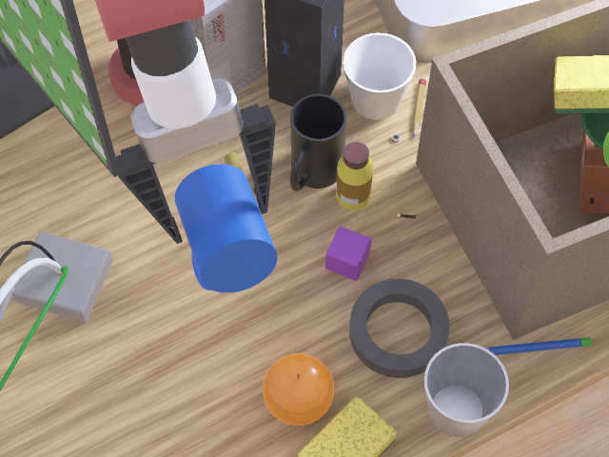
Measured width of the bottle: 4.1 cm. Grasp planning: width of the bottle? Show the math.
Physical size: about 4.1 cm (your figure)
No estimate is needed, so the answer is 4.1 cm.
